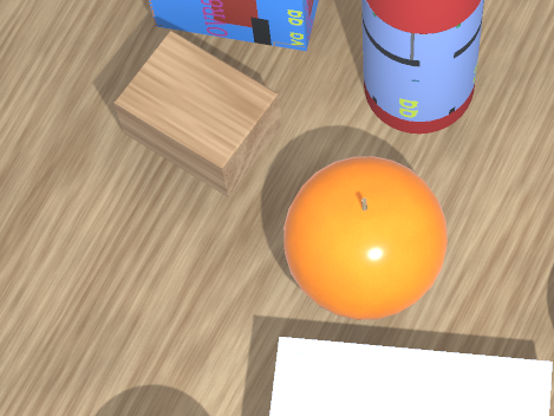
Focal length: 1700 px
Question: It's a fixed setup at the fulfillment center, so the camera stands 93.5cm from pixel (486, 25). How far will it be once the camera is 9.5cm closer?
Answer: Going by the figure you gave, it's 84cm.

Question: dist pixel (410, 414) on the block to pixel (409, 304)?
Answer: 6.2cm

